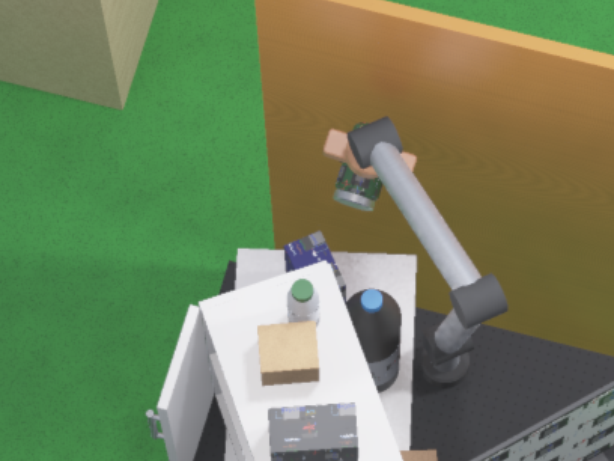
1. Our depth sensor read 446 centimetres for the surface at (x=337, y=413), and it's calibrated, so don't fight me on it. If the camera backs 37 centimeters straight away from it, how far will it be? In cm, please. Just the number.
483
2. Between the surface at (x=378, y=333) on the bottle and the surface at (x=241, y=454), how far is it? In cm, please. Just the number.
41
